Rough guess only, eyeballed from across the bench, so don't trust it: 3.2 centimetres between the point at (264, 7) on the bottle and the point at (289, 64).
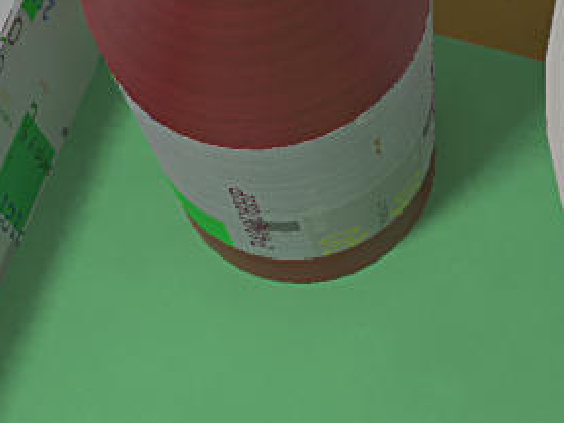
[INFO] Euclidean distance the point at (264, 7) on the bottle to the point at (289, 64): 1 centimetre.
